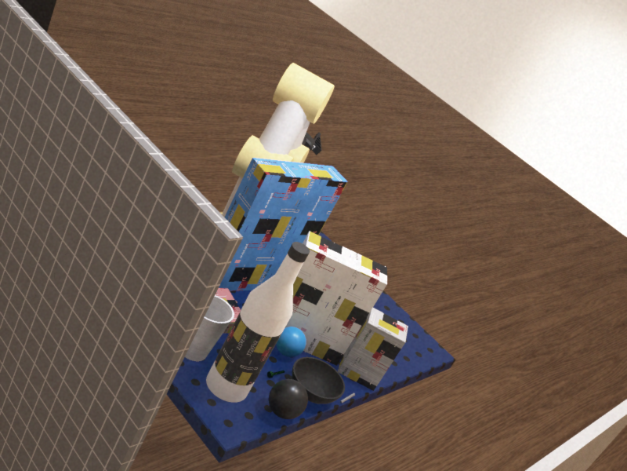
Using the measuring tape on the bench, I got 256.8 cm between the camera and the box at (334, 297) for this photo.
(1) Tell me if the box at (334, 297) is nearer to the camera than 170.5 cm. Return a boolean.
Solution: False
